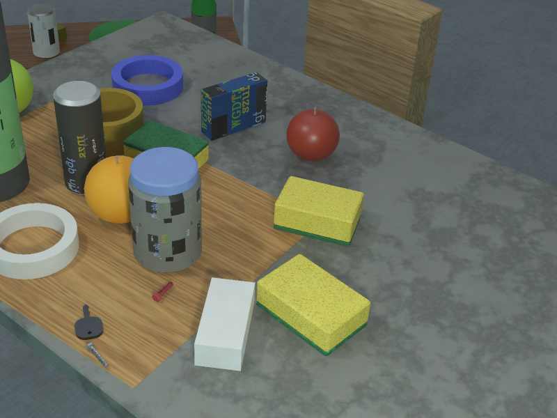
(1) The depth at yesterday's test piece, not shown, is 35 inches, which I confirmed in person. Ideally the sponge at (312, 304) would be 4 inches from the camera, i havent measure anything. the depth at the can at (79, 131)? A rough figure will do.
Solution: 39 inches.
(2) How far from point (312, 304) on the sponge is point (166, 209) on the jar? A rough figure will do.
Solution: 7 inches.
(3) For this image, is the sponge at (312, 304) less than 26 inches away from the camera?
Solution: No.
